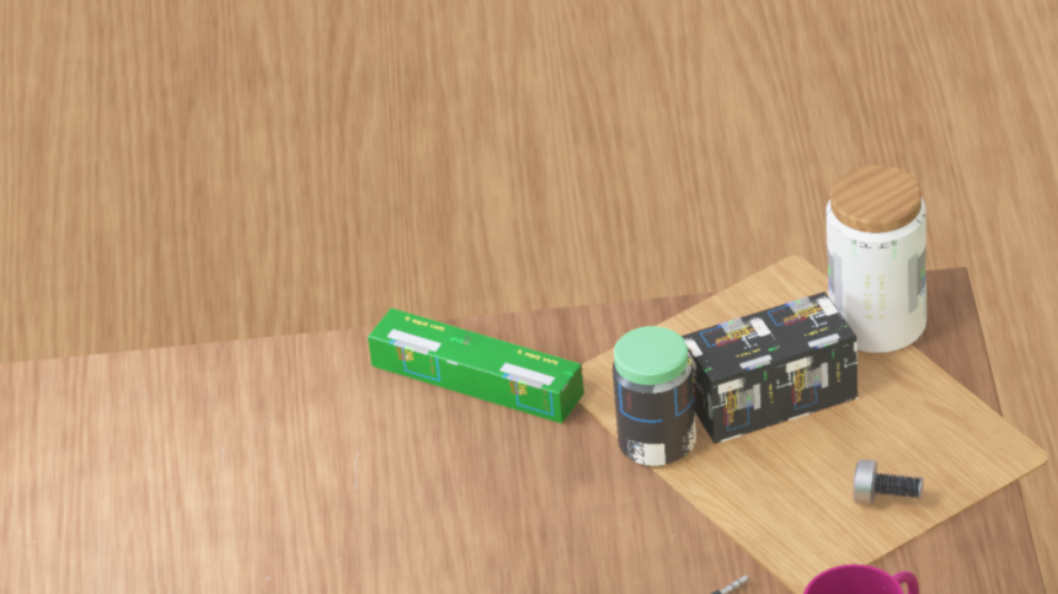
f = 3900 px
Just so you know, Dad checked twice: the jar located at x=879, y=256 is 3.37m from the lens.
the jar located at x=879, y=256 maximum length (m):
0.17
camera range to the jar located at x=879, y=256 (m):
3.37
